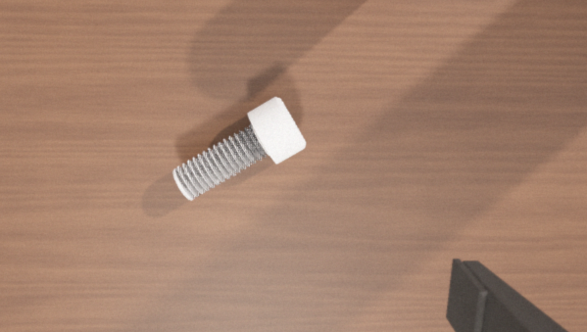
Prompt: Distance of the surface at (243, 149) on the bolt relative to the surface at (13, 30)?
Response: It's about 10.8 cm.

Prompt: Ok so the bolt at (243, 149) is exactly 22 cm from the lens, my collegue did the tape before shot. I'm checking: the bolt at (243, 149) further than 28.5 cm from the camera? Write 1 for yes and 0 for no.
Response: 0

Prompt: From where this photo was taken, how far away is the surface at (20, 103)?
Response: The depth is 22.5 cm.

